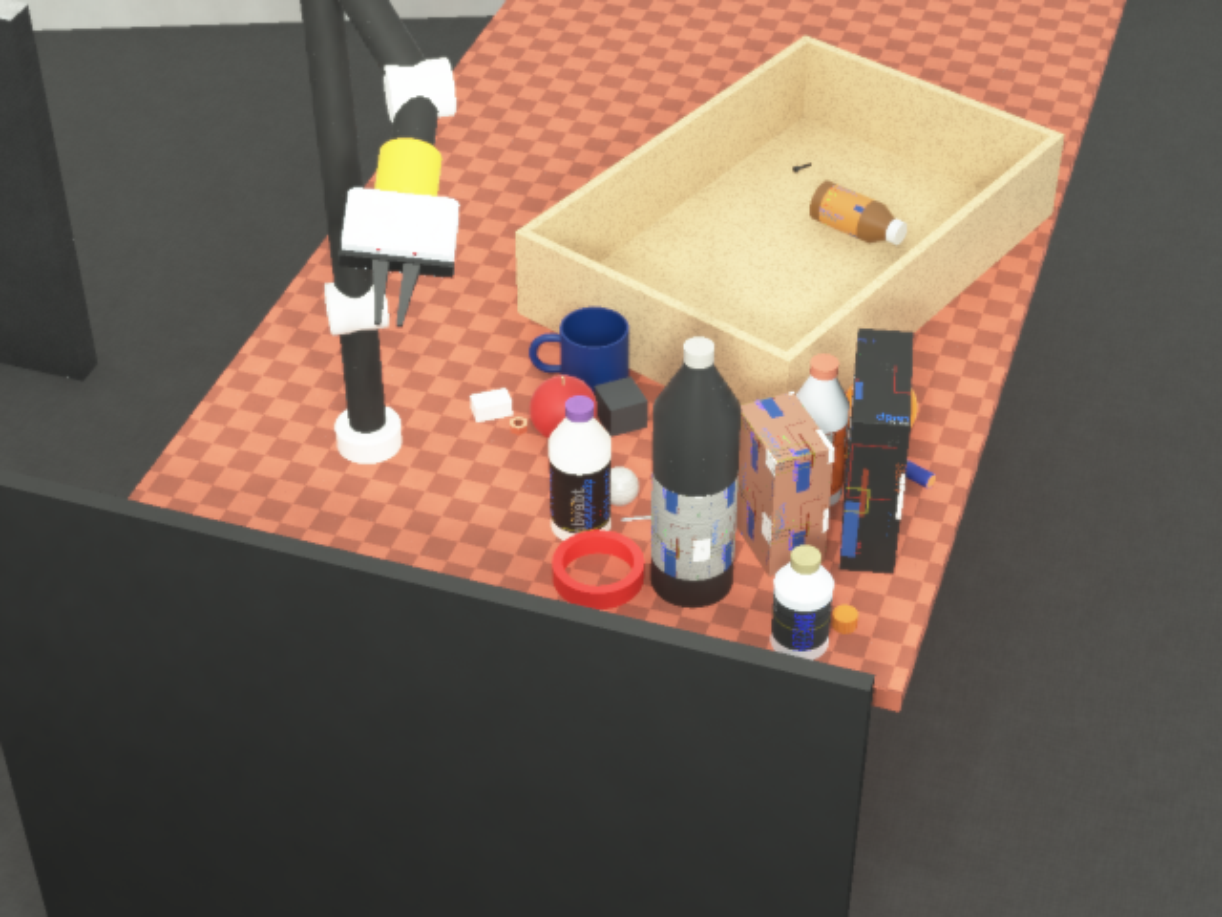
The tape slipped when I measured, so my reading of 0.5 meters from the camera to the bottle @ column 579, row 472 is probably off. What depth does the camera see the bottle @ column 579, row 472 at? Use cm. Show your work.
Real span ≈ 6.2 cm
Opposite edges: (550, 468), (610, 468)
Span in the image = 610 - 550 = 60 px
Focal length ≈ 2180 px
Distance = focal length × real span / span in the image = 2180 × 6.2 / 60 = 225.3 cm
